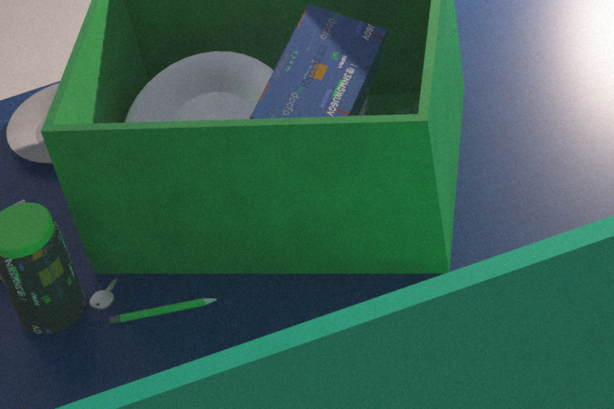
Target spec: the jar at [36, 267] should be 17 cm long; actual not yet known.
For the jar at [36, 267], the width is 7 cm.
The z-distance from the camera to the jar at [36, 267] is 152 cm.
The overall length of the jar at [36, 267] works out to 15 cm.
